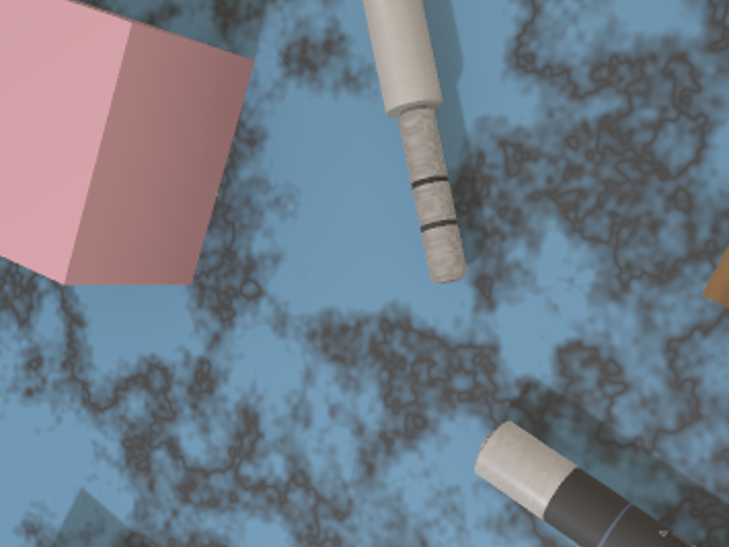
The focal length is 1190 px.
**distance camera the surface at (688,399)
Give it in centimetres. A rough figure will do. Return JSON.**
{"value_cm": 19}

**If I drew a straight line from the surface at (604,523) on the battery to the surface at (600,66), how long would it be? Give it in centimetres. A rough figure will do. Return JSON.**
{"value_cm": 7}

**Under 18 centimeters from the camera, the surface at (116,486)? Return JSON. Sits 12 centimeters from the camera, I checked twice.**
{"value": true}

